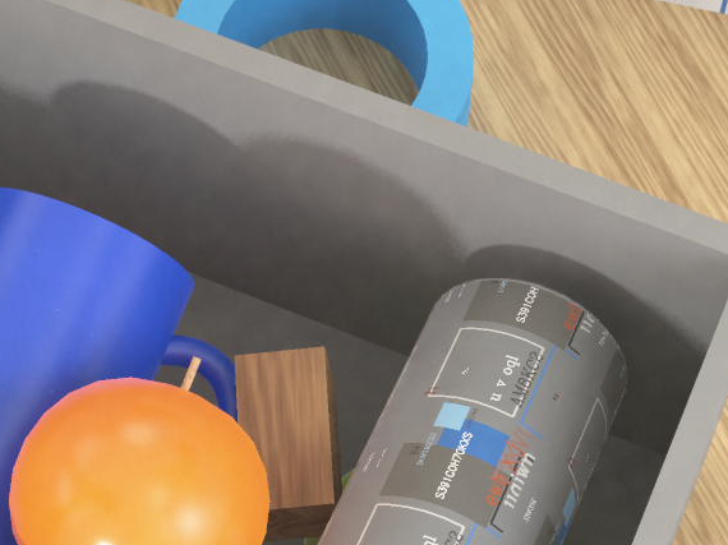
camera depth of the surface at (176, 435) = 73 cm.
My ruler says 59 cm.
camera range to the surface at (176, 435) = 59 cm.
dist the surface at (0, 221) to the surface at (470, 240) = 11.9 cm.
